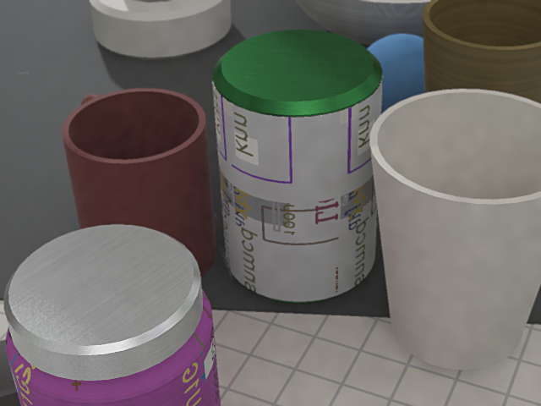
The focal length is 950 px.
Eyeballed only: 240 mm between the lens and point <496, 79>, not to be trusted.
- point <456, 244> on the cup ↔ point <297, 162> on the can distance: 77 mm
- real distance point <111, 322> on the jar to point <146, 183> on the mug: 132 mm
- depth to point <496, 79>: 422 mm
